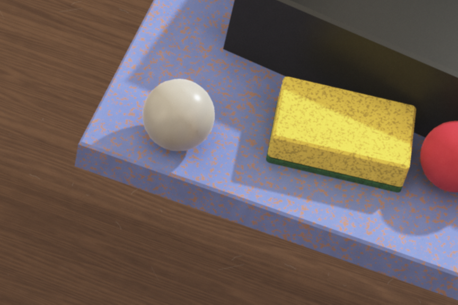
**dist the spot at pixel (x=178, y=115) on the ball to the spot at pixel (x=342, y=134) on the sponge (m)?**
0.14

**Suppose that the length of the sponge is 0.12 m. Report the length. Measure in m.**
0.12

